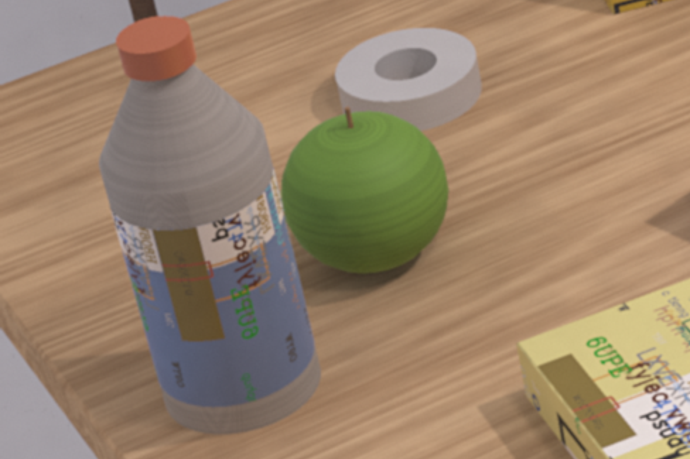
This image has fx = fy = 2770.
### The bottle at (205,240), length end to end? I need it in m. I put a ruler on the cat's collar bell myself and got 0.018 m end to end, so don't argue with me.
0.186

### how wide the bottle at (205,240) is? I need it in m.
0.068

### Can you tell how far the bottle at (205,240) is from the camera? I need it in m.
1.138

